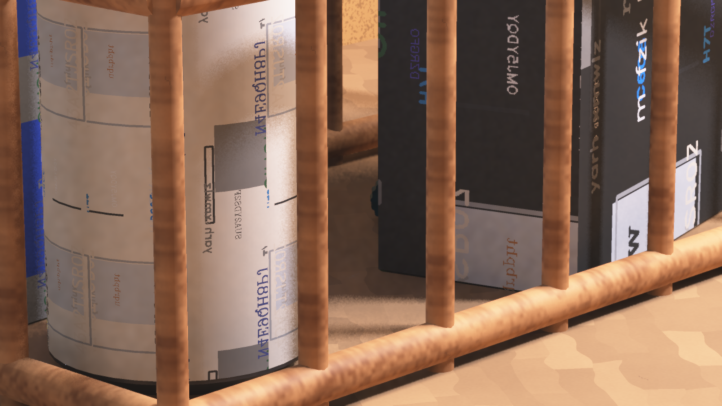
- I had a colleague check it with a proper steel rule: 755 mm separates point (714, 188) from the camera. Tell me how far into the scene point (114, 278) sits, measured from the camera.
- 599 mm
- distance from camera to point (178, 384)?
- 559 mm
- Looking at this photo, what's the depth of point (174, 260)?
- 552 mm
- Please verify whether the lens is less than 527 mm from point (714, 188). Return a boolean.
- False
